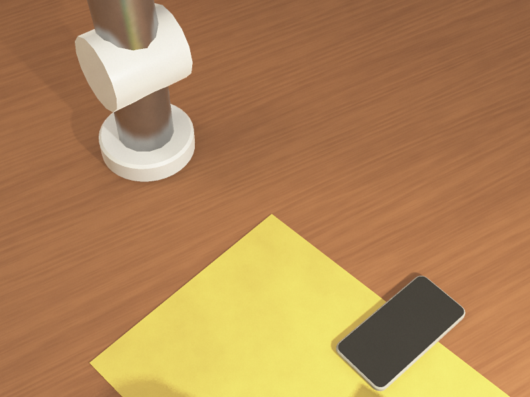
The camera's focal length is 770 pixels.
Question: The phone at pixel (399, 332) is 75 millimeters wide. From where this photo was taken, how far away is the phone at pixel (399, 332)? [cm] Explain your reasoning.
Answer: True span = 7.5 cm (as stated)
Opposite edges: (379, 307), (422, 355)
Apparent span = sqrt((422 - 379)^2 + (355 - 307)^2) = 64 px
Distance from the camera = focal length * true span / apparent span = 770 * 7.5 / 64 = 90.2 cm
